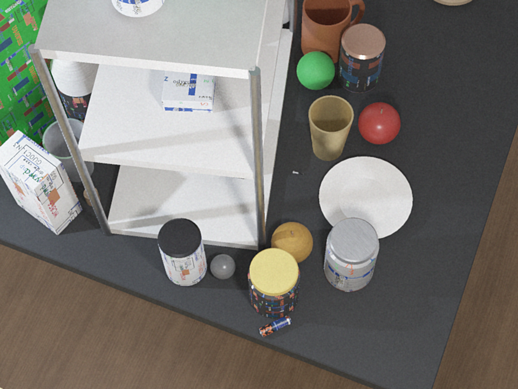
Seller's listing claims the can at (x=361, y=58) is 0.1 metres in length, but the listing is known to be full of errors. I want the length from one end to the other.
It's about 0.12 metres long.
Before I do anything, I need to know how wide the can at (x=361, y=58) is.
0.07 metres or so.
